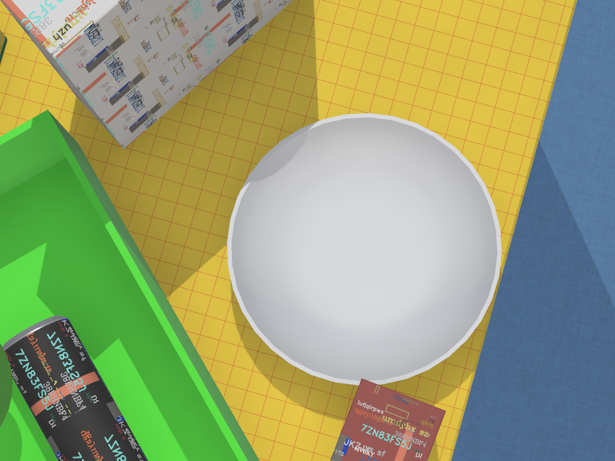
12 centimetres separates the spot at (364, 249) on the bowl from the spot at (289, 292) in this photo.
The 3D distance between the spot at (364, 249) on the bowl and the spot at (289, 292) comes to 12 centimetres.
